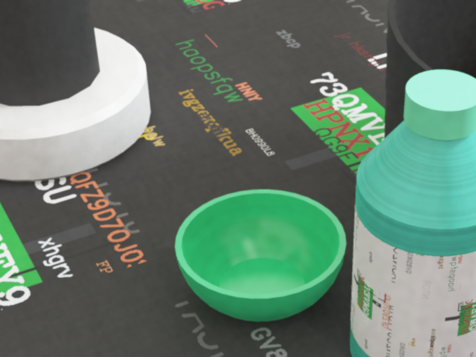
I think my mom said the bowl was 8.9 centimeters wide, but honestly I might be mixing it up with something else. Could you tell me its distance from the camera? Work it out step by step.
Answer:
Physical size ≈ 7.8 cm
Opposite edges: (176, 255), (344, 255)
Apparent size = 344 - 176 = 168 px
Focal length ≈ 1060 px
Depth = focal length · physical size / apparent size = 1060 · 7.8 / 168 = 49.2 cm
